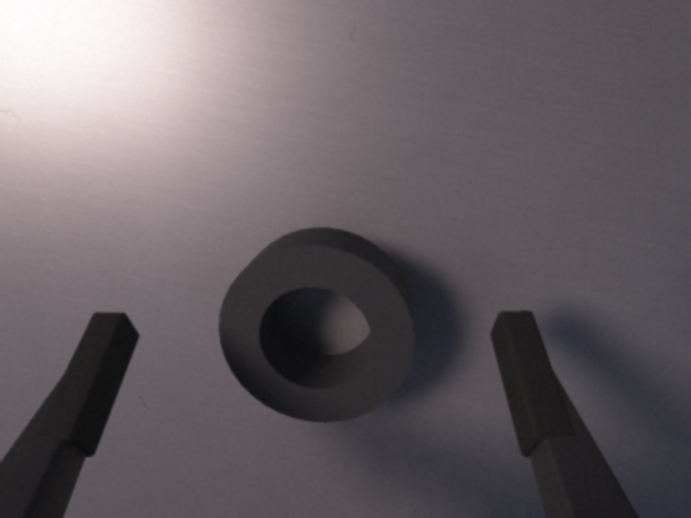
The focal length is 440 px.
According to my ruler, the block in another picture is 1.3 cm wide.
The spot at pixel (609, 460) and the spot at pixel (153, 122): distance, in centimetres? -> 18.1 cm or so.
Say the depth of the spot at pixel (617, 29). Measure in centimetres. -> Somewhere near 10.9 cm.
